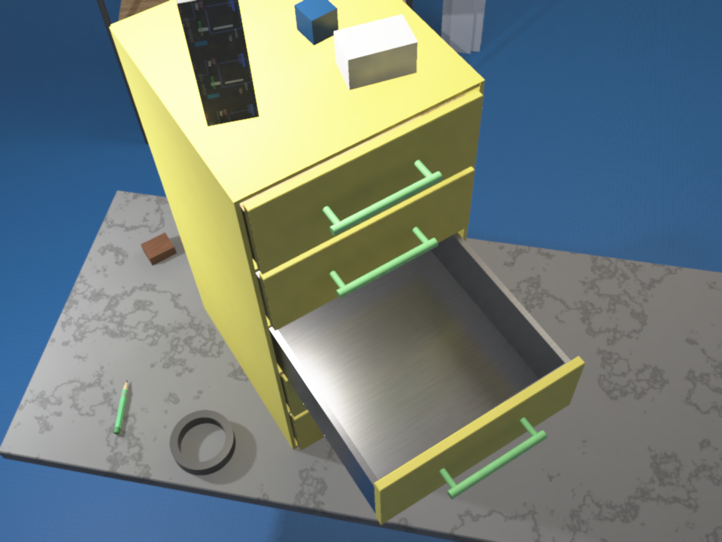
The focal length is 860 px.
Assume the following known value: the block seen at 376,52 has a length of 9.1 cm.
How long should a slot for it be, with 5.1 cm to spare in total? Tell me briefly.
Going by the figure you gave, it's 14.2 cm.
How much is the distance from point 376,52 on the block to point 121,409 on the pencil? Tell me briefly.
I get 79.2 cm.
